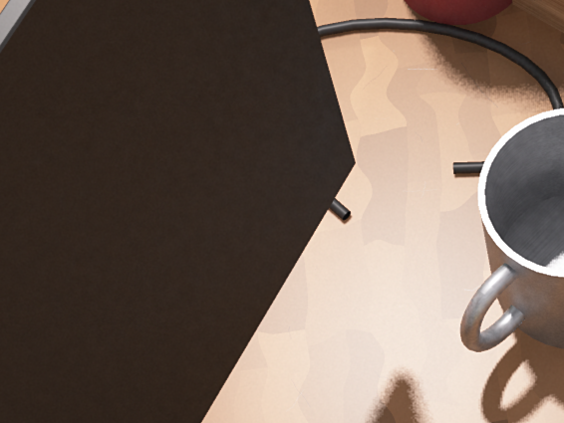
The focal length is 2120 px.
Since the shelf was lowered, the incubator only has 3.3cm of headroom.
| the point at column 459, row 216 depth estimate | 113cm |
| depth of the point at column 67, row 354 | 79cm |
